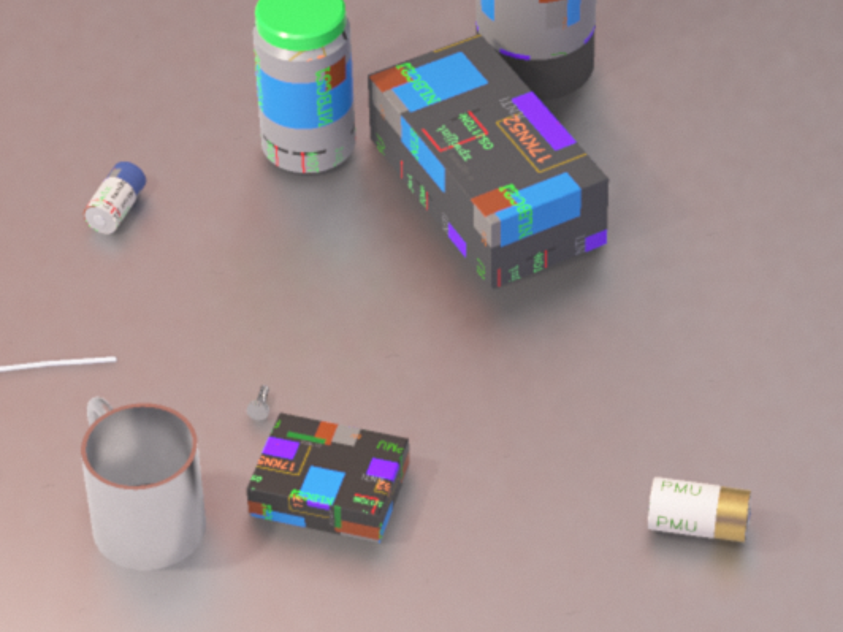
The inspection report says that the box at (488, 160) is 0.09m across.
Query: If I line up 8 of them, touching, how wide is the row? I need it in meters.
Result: 0.72m
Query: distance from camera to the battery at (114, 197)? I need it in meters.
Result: 1.72m
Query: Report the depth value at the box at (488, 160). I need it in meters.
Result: 1.68m
